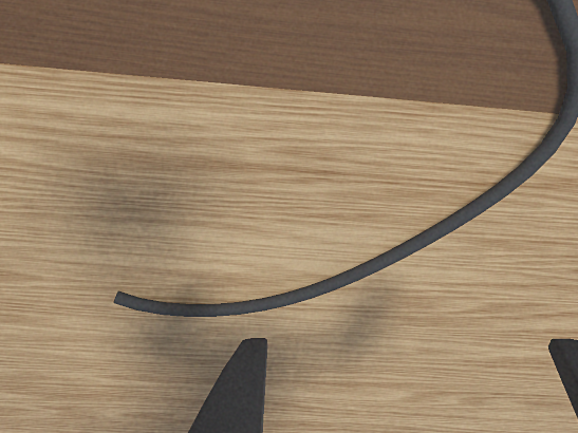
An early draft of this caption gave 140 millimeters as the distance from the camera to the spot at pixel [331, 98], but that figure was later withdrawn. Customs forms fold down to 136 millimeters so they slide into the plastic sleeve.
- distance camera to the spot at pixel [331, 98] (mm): 179
